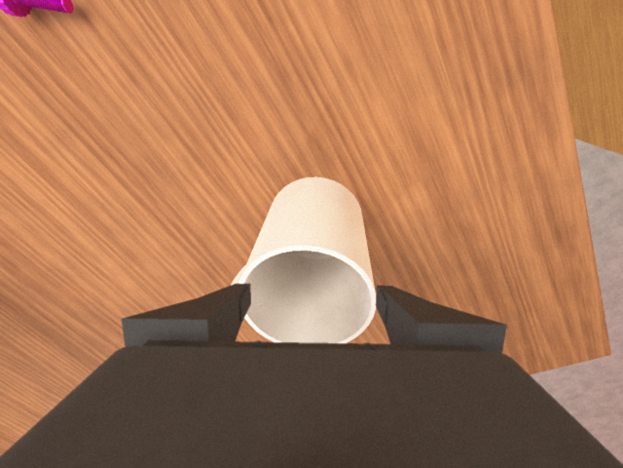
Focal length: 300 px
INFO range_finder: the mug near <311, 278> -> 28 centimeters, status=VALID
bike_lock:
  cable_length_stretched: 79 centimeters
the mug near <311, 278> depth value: 28 centimeters
